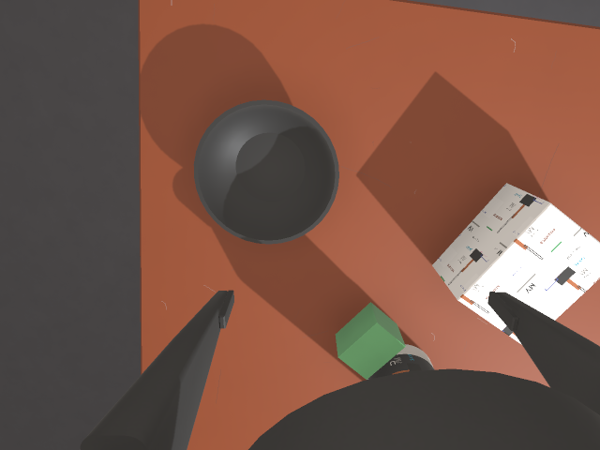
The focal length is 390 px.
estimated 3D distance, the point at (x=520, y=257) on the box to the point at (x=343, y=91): 174 millimetres
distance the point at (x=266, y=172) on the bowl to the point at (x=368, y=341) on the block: 164 millimetres
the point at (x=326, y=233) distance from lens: 333 millimetres
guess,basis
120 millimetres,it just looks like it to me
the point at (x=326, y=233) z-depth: 333 millimetres
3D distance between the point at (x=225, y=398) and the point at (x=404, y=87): 332 millimetres
